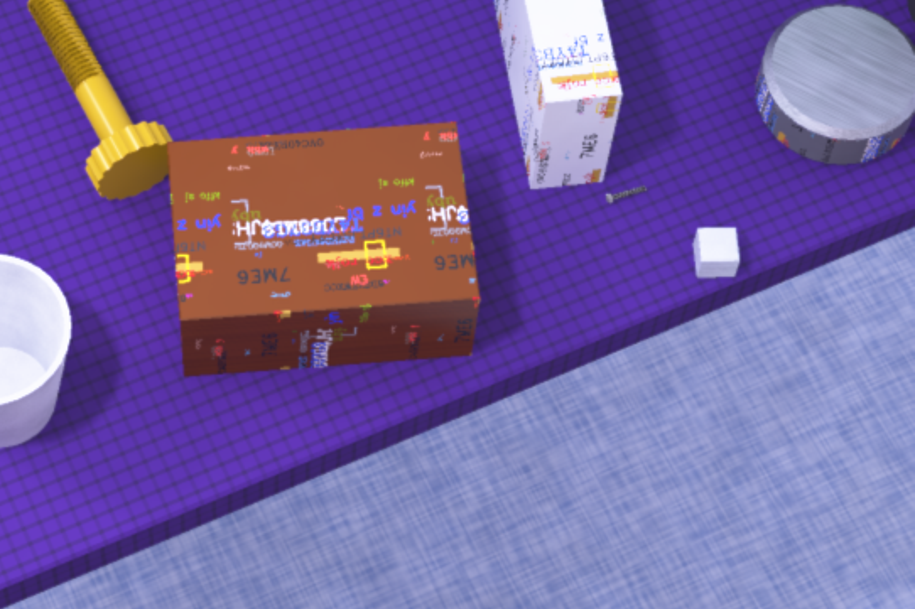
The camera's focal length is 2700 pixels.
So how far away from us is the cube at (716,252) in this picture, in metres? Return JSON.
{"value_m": 1.4}
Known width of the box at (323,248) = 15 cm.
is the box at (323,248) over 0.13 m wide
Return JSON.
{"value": true}
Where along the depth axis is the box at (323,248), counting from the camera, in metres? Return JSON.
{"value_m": 1.37}
